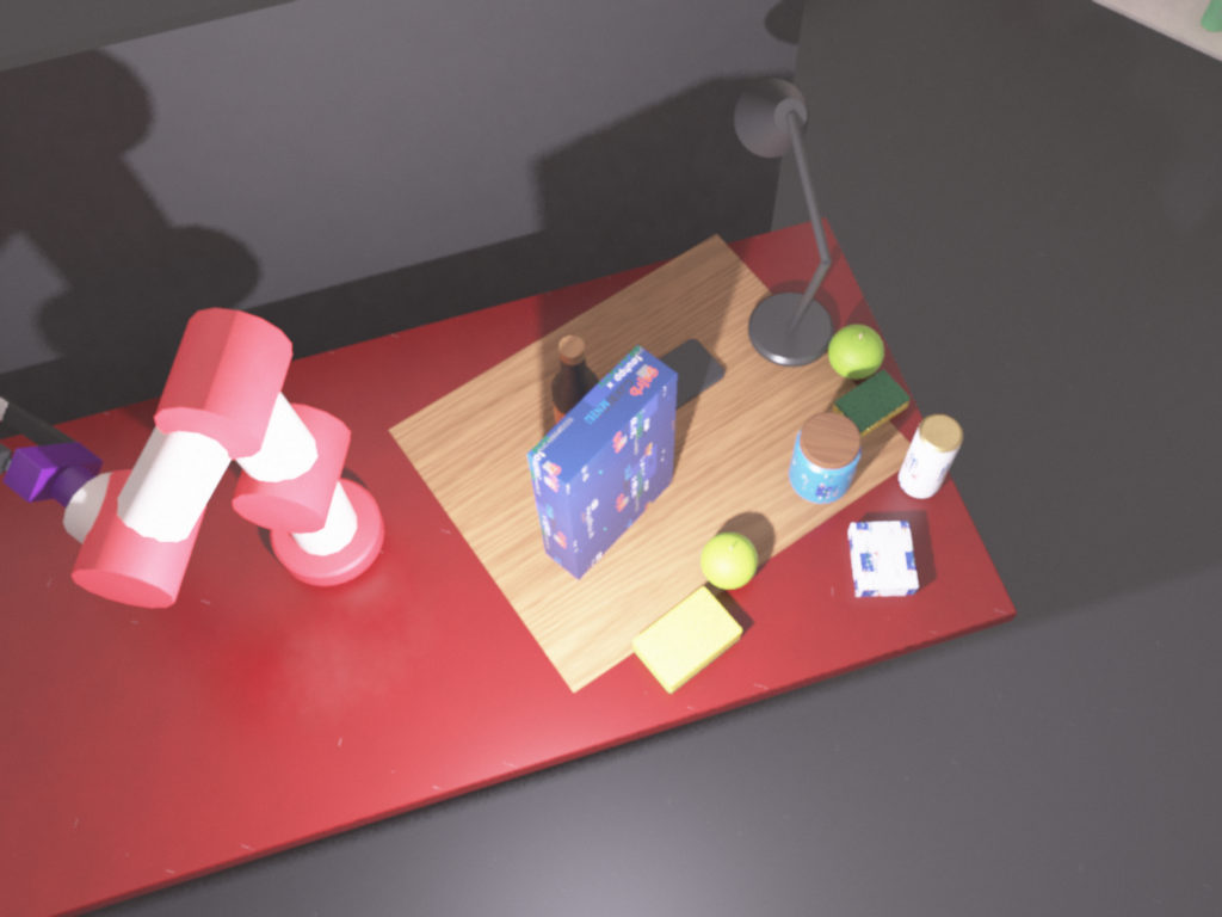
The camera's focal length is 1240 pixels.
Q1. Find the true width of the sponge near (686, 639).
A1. approx. 0.08 metres

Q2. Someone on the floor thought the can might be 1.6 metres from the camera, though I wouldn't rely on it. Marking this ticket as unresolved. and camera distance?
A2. approx. 1.49 metres

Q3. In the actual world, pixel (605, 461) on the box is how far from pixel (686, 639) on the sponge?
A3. approx. 0.26 metres

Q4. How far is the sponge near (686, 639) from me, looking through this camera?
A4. approx. 1.48 metres

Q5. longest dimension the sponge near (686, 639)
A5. approx. 0.11 metres

